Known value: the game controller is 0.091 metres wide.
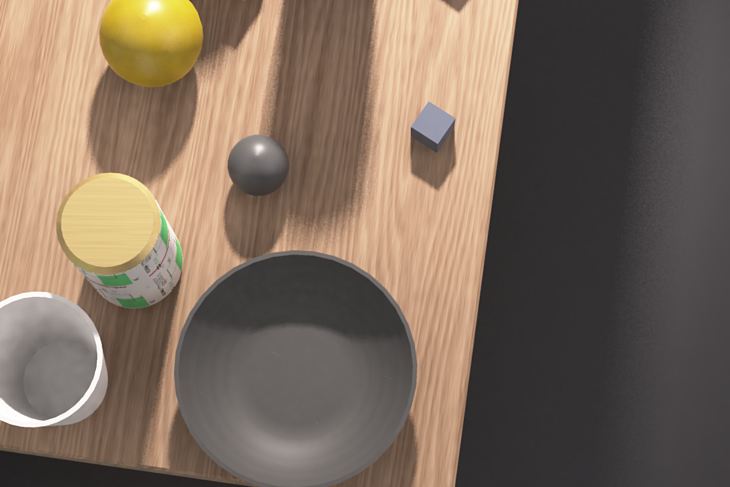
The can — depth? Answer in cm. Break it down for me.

Actual span: about 6.3 cm
Opposite edges: (78, 269), (162, 213)
Span in the image = sqrt((162 - 78)^2 + (269 - 213)^2) = 101 px
Focal length: about 1670 px
Depth = focal length * actual span / span in the image = 1670 * 6.3 / 101 = 104.2 cm
